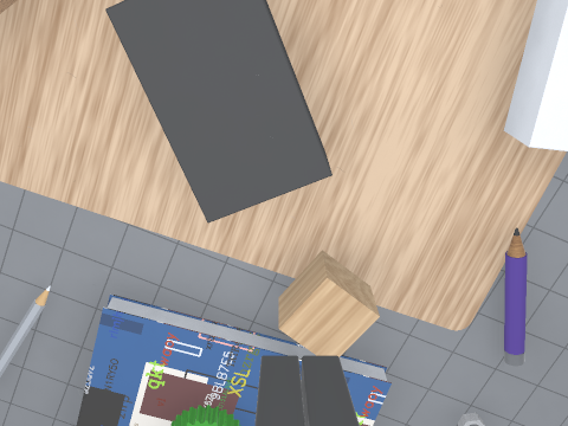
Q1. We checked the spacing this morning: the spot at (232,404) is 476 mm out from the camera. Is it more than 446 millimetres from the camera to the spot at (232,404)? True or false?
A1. true

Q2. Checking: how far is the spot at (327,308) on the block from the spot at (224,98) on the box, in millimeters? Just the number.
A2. 161

